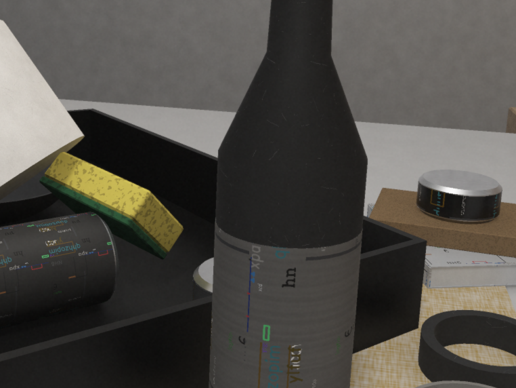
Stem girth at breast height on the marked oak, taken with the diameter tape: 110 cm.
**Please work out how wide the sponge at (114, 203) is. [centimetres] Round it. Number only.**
4

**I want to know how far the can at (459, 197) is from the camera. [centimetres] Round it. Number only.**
73

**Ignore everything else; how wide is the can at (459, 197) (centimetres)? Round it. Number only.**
8

